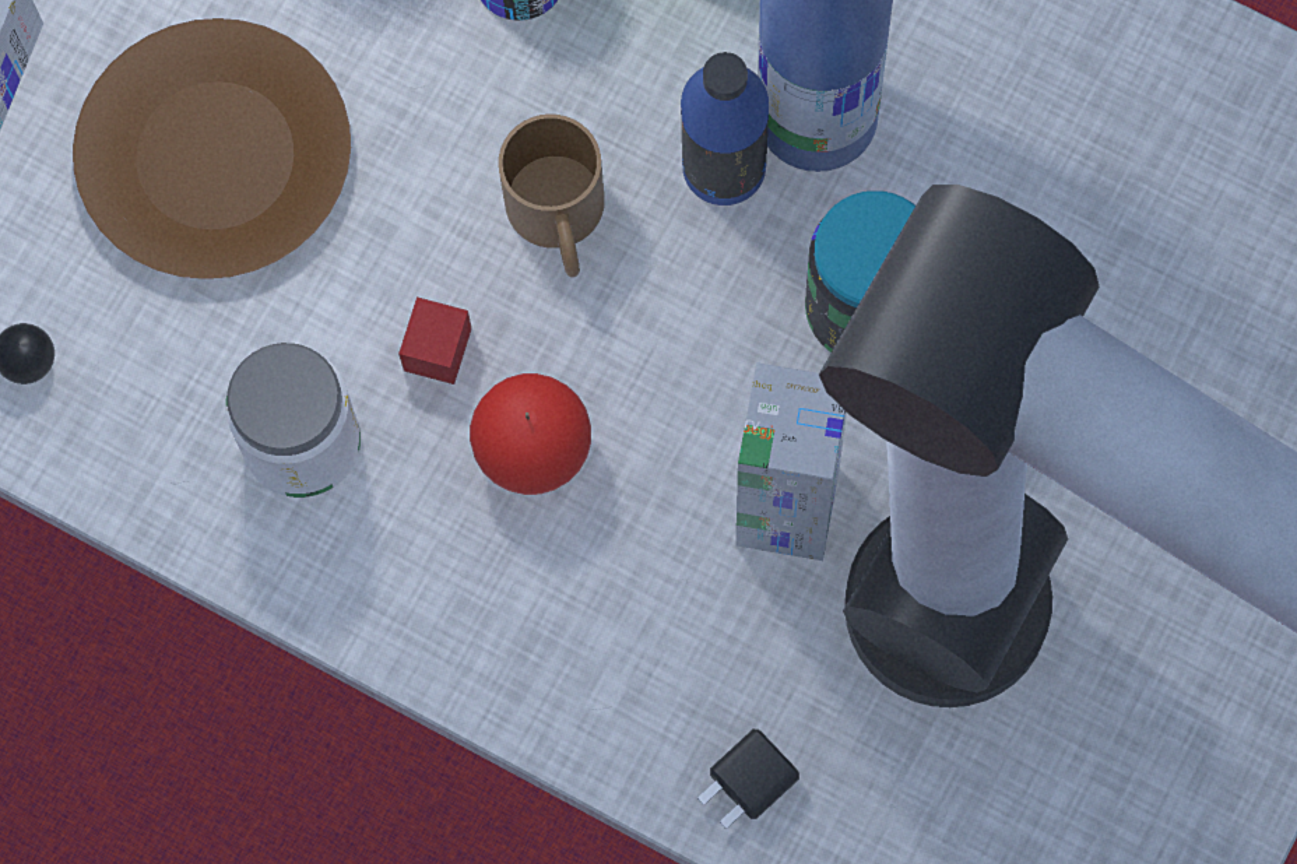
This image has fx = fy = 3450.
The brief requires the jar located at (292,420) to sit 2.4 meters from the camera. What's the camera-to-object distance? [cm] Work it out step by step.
Physical span ≈ 8.0 cm
Opposite edges: (237, 440), (350, 399)
Span in pixels = √((350 - 237)² + (440 - 399)²) = 120 px
Depth = focal length × physical span / span in pixels = 3450 × 8.0 / 120 = 230.0 cm
